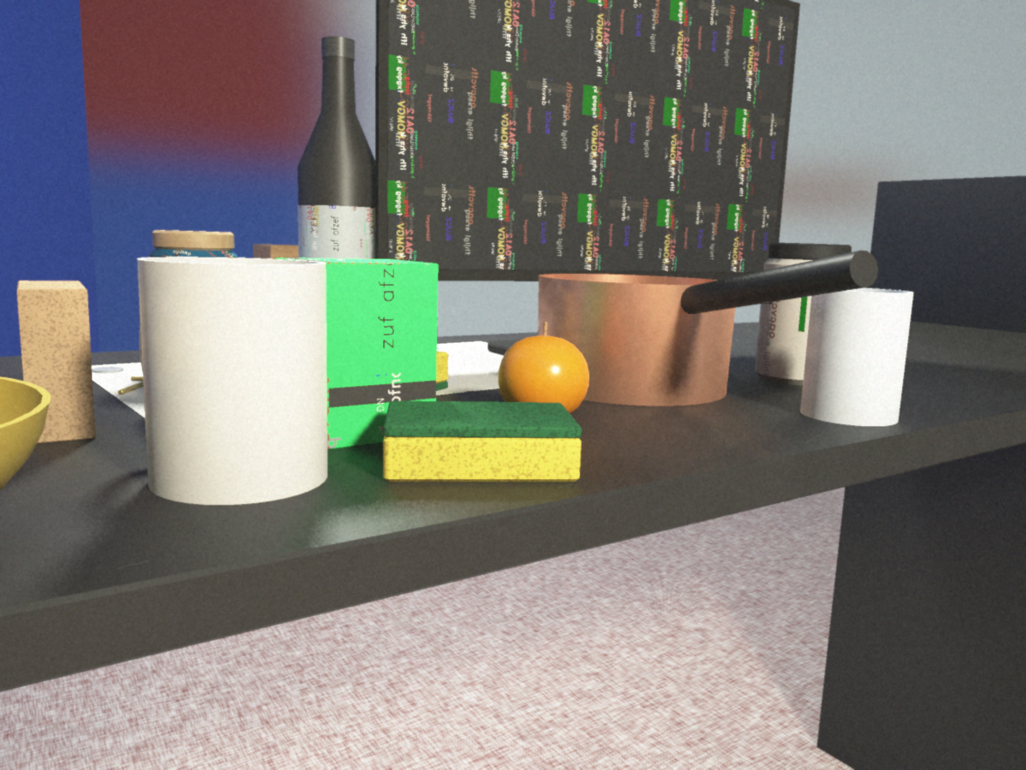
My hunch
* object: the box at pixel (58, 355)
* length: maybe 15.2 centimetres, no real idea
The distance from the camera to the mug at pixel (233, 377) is 36.9 centimetres.
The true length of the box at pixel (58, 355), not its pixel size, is 9.4 centimetres.
